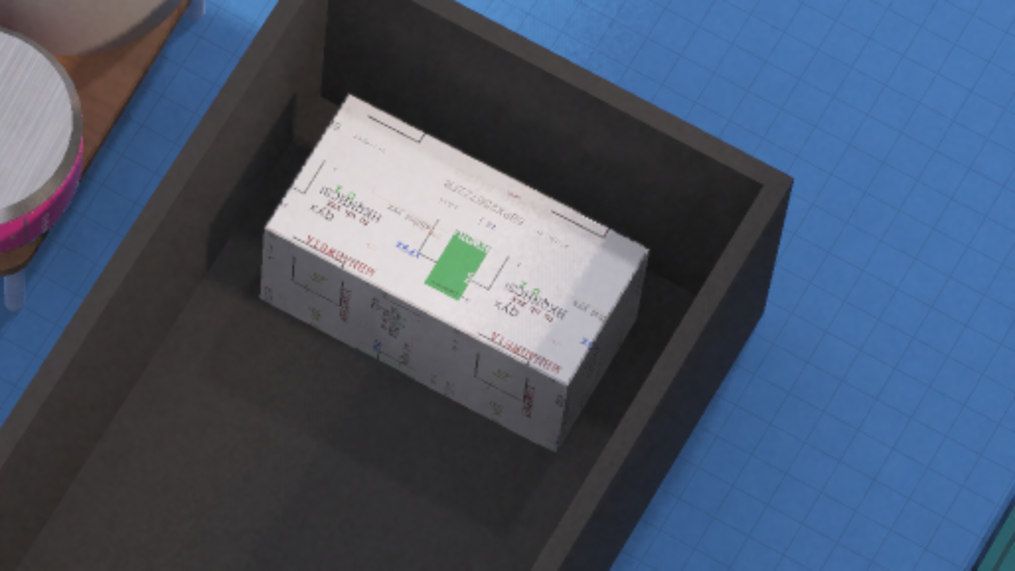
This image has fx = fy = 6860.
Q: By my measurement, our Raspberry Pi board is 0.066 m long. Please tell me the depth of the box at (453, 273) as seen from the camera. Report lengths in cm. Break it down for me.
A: Real span ≈ 8.7 cm
Edge pixels: (400, 369), (502, 173)
Span in the image = √((502 - 400)² + (369 - 173)²) = 221 px
Depth = focal length · real span / span in the image = 6860 · 8.7 / 221 = 270.1 cm
